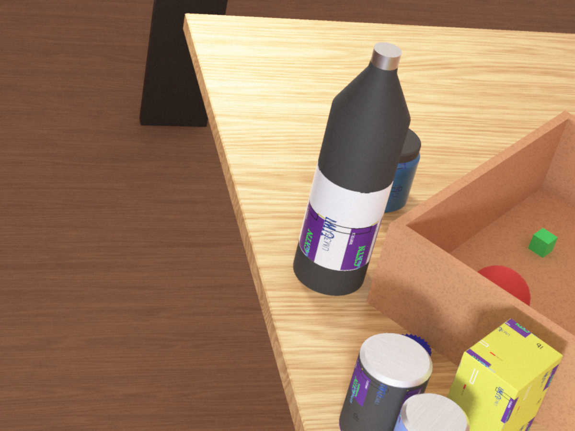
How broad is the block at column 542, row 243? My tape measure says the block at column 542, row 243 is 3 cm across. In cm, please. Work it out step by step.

Actual size = 3.0 cm (your figure)
So the width is 3.0 cm.
